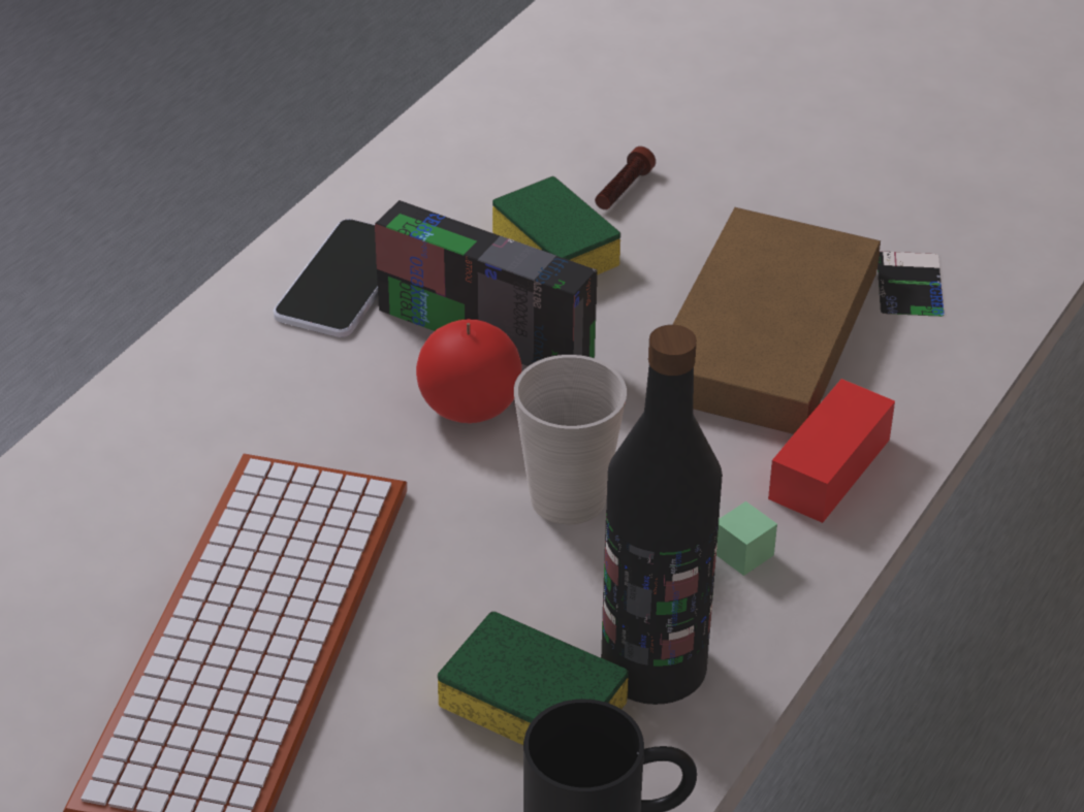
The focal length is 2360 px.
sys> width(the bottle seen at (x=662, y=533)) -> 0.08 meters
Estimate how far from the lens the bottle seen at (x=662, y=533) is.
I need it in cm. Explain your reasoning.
Real span = 8.0 cm (from the question)
Edge pixels: (606, 512), (719, 516)
Span in pixels = sqrt((719 - 606)^2 + (516 - 512)^2) = 113 px
Depth = focal length * real span / span in pixels = 2360 * 8.0 / 113 = 167.1 cm
